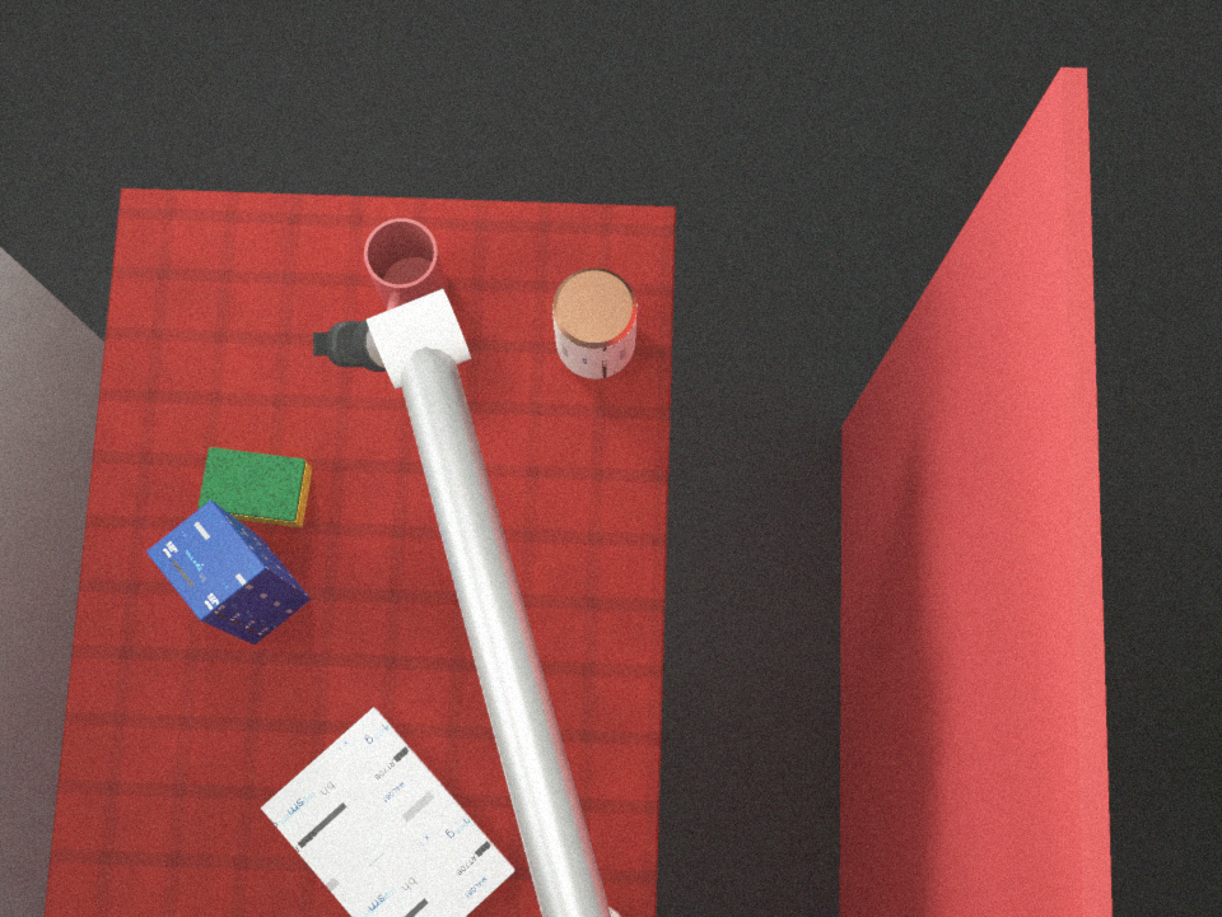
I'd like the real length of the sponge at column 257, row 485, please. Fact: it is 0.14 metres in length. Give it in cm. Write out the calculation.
True size = 14.0 cm (your figure)
So the length is 14.0 cm.
